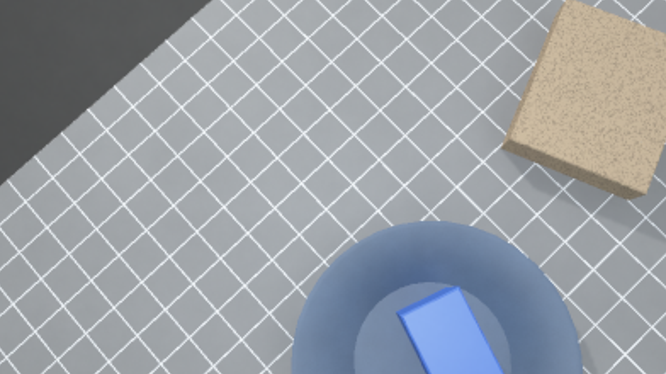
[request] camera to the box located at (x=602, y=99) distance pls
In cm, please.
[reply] 33.6
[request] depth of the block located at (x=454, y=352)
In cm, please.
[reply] 28.7
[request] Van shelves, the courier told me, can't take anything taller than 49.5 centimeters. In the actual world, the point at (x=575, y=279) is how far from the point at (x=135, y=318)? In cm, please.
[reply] 27.3
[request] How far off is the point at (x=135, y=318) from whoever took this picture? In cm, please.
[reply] 35.3
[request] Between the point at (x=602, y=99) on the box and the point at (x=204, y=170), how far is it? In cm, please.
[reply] 24.9
